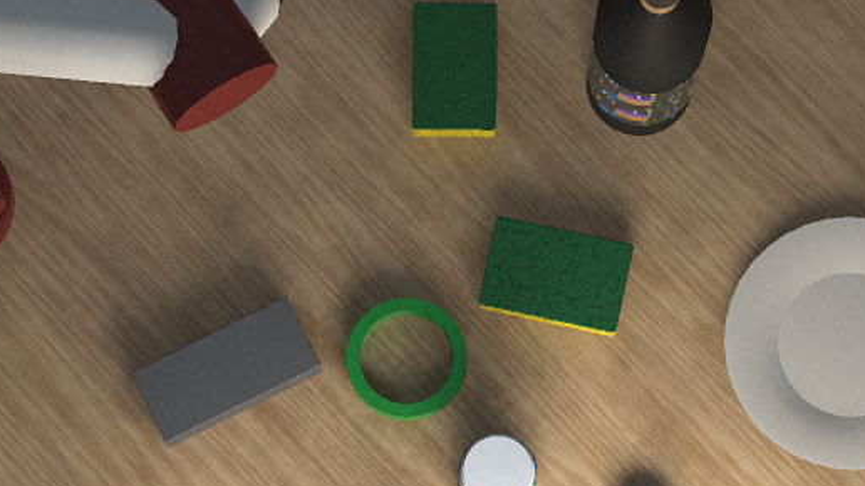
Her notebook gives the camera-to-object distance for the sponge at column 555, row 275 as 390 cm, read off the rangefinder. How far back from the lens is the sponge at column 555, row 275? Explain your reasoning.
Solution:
Depth: about 390.0 cm (given)
There's nothing to calculate: the depth is 390.0 cm.
